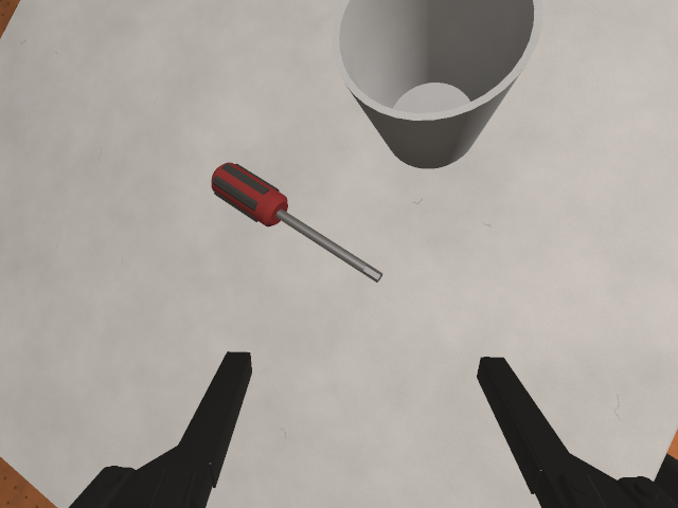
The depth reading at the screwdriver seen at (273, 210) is 223 mm.
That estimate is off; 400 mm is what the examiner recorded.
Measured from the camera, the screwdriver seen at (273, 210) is 400 mm away.
